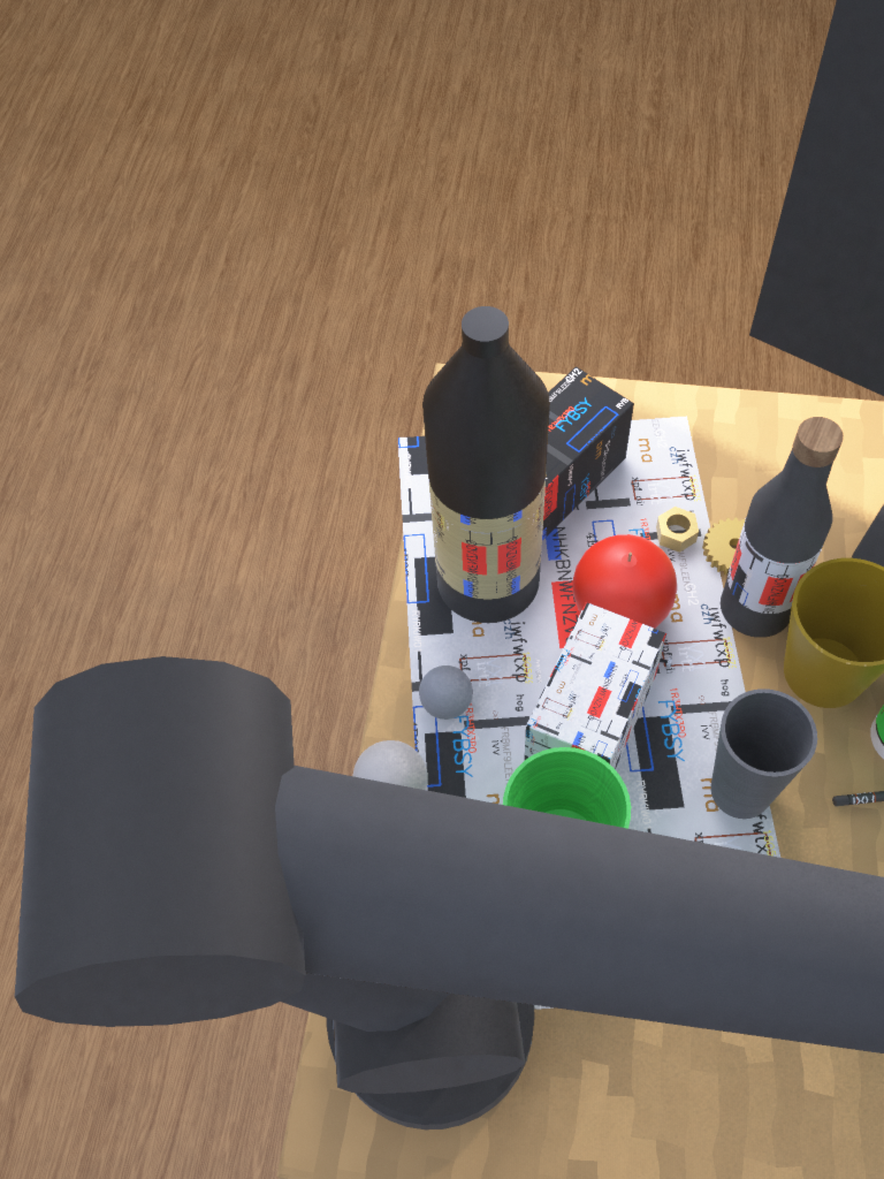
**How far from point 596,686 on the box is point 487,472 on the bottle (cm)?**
18.5 centimeters

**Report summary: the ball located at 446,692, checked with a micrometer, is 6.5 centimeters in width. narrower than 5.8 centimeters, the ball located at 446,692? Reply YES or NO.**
NO

